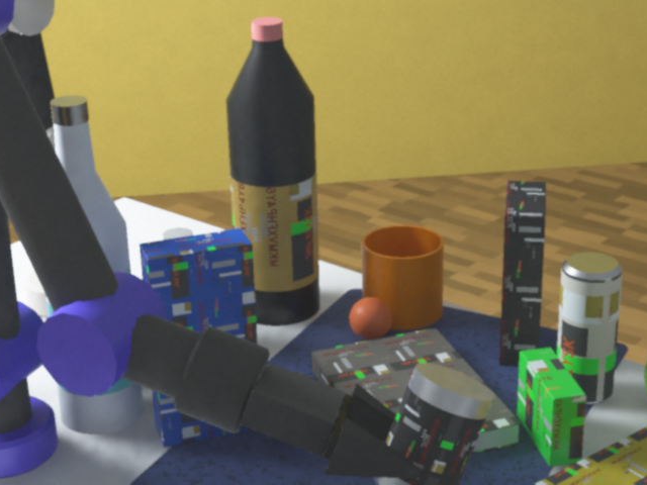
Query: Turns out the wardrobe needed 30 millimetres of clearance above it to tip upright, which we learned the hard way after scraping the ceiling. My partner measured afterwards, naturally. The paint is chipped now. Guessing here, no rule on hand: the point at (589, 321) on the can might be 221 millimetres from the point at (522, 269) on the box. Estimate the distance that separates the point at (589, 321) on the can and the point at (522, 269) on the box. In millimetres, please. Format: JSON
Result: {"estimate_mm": 93}
